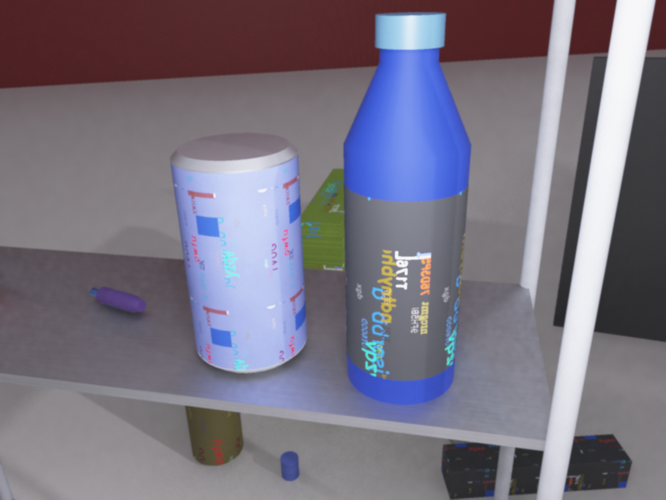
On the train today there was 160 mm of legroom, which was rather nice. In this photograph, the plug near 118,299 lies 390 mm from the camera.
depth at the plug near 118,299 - 390 mm.
